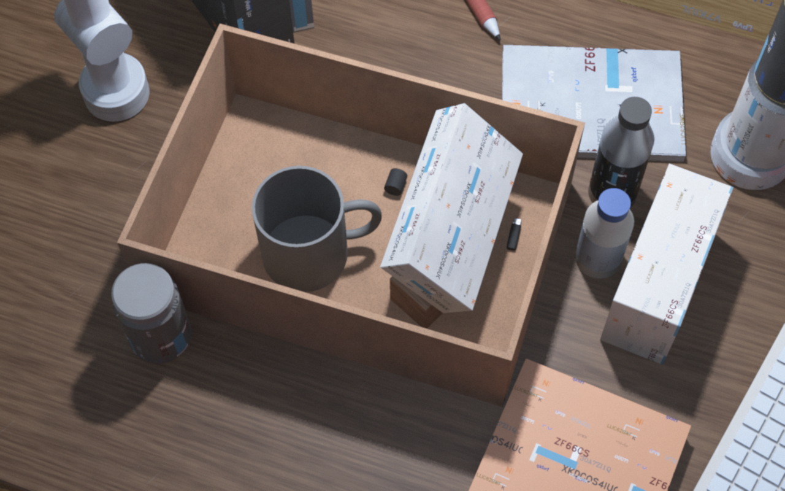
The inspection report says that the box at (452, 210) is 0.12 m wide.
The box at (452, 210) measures 0.12 m across.
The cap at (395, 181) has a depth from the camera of 1.69 m.
